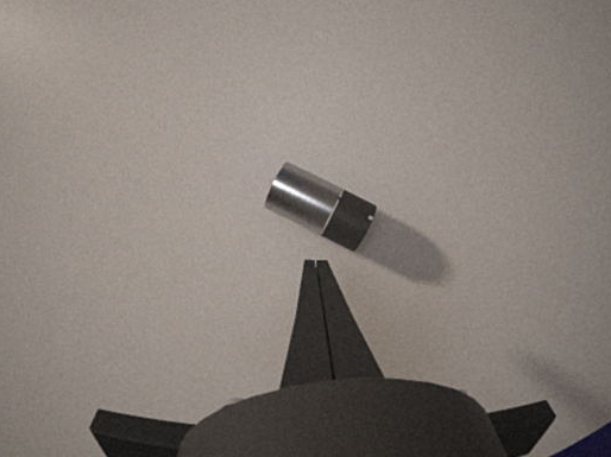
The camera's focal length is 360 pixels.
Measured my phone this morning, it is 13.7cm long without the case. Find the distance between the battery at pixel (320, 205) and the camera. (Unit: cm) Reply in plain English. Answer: Depth: 16.7cm.
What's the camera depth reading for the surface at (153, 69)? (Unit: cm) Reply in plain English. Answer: Depth: 19.2cm.
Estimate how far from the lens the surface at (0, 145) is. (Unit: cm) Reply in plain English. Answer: It's 20.6cm away.
